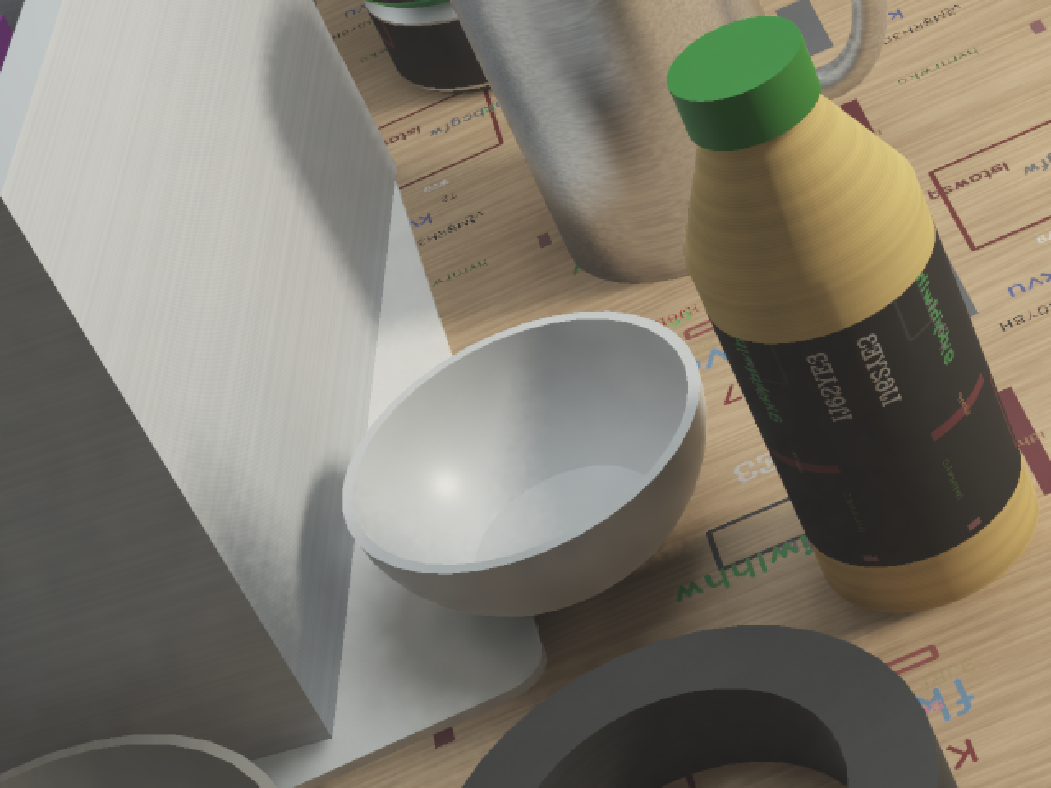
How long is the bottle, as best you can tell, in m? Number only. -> 0.145
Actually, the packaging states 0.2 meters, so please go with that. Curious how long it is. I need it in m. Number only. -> 0.2
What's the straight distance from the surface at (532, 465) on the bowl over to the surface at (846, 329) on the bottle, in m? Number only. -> 0.209
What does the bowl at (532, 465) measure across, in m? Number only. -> 0.125
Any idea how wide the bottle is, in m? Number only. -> 0.072
